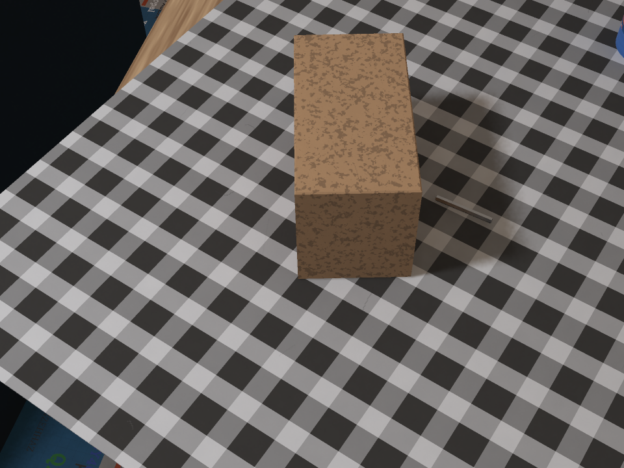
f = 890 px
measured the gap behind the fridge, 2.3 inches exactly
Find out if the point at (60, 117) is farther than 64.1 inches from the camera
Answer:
no
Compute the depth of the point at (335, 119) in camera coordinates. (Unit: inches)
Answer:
18.5 inches
